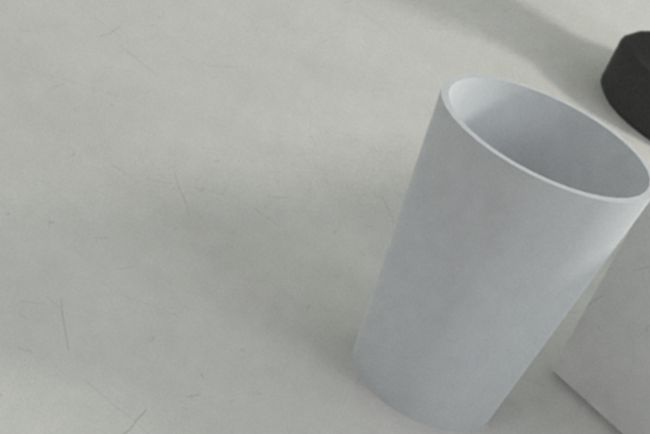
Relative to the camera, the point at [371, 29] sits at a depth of 0.923 m.
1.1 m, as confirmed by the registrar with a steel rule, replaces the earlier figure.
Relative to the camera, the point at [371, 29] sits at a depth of 1.1 m.
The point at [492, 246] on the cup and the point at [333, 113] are 0.323 m apart.
